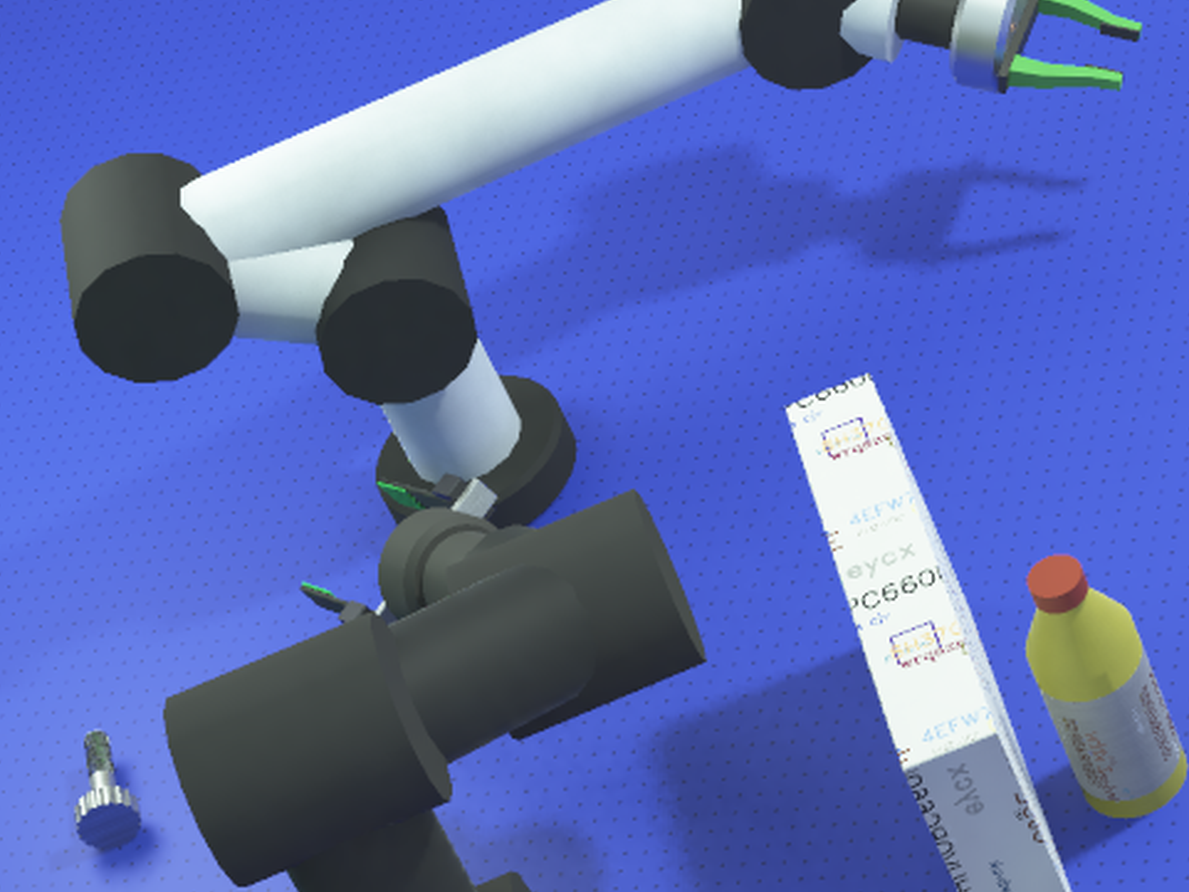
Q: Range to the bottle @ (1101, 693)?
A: about 2.03 m
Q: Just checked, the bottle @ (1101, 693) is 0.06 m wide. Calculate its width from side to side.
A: 0.06 m
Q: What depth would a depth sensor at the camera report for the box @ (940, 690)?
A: about 1.98 m
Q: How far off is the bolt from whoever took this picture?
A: about 2.33 m
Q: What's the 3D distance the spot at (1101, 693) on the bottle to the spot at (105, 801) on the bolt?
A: about 0.65 m
